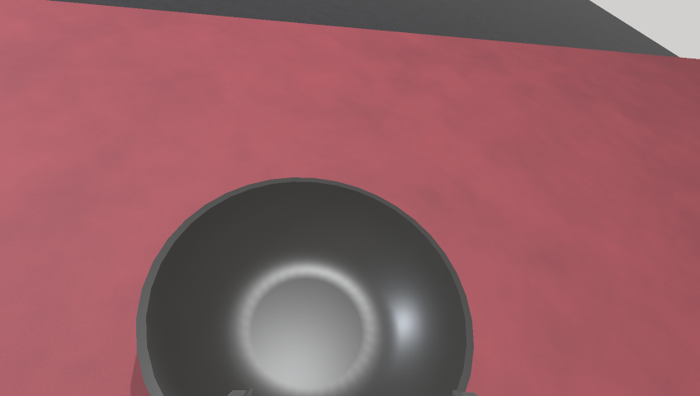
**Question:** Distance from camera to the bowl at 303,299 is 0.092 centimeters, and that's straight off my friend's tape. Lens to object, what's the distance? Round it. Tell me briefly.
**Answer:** 0.092 centimeters can't be right. It looks like about 18 centimeters.

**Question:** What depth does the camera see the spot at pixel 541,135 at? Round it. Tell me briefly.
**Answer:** 35 centimeters from the camera.

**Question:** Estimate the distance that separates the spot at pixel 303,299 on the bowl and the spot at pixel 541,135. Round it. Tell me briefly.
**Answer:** They're about 28 centimeters apart.

